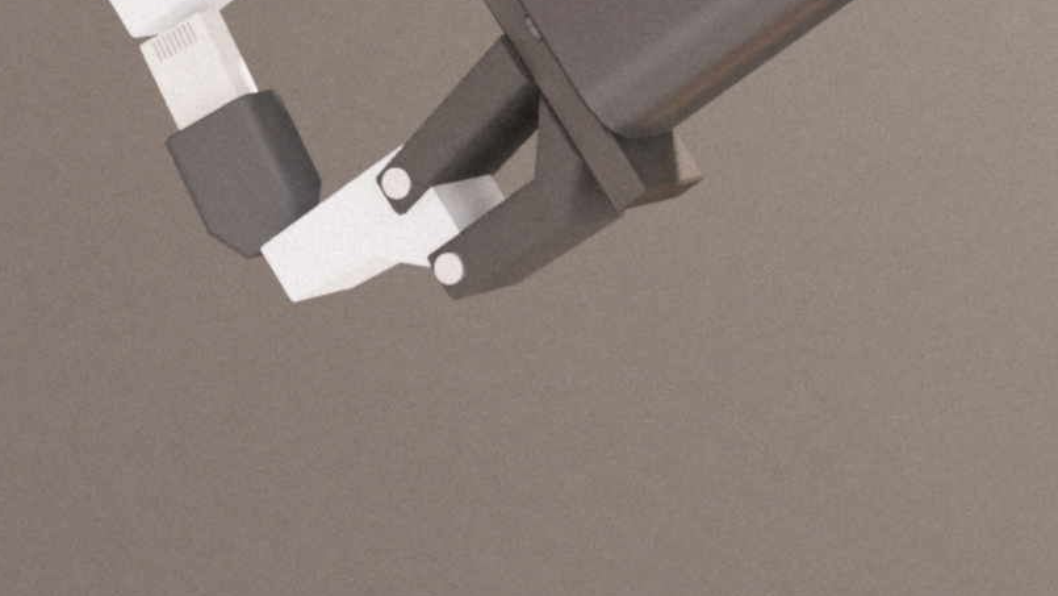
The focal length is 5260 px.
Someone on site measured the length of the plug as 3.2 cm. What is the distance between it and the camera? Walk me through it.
Physical size = 3.2 cm (your figure)
Opposite edges: (177, 24), (278, 234)
Size in the image = √((278 − 177)² + (234 − 24)²) = 233 px
Depth = focal length × physical size / size in the image = 5260 × 3.2 / 233 = 72.2 cm
